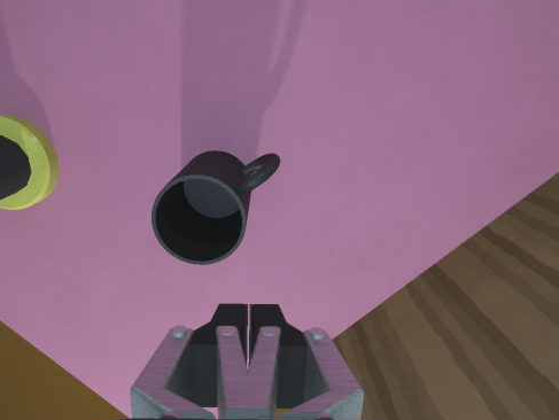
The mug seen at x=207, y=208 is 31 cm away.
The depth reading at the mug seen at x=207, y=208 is 31 cm.
